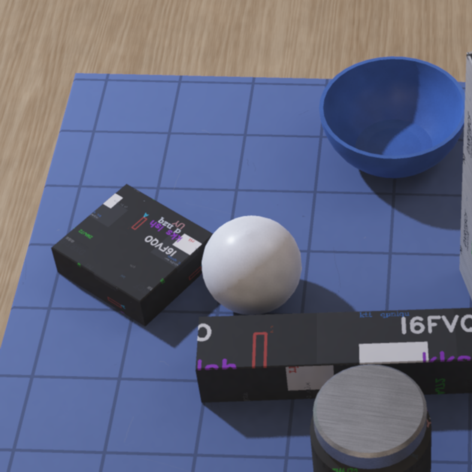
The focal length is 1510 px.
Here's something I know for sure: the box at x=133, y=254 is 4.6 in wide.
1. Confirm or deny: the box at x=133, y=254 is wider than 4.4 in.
Yep.
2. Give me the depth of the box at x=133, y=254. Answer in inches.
Roughly 54.1 in.
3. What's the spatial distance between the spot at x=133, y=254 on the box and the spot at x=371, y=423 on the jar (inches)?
Roughly 13.9 in.
